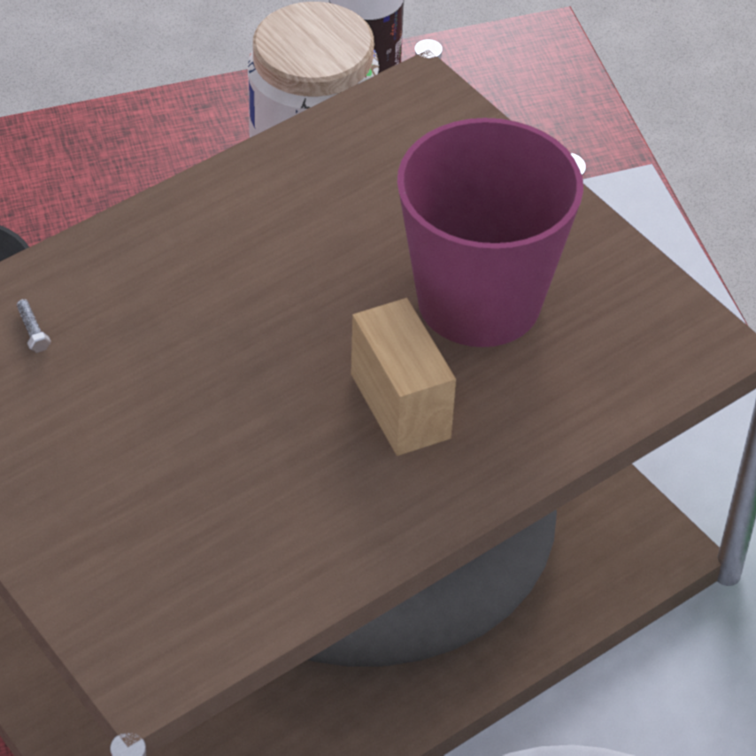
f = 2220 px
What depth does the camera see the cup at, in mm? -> The depth is 1080 mm.
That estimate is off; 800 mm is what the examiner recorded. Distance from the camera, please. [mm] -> Based on your figure, 800 mm.
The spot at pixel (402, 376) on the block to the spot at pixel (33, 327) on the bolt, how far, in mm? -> I get 140 mm.
